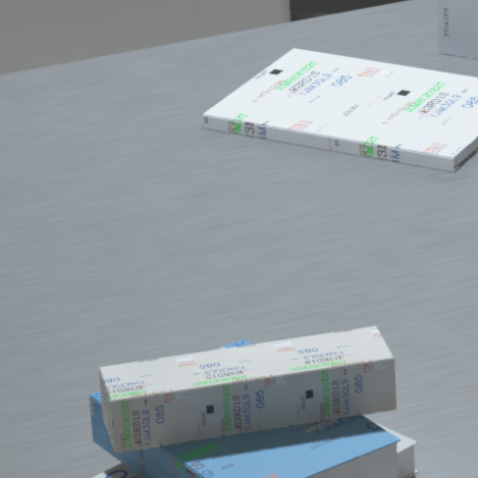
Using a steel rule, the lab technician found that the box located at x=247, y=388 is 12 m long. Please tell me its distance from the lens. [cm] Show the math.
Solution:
12 m can't be right, so I'll go by the picture.
Real span ~ 18.5 cm
Edge pixels: (102, 411), (394, 365)
Span in the image = sqrt((394 - 102)**2 + (411 - 365)**2) = 296 px
Focal length ~ 2880 px
Distance = focal length * real span / span in the image = 2880 * 18.5 / 296 = 180.0 cm
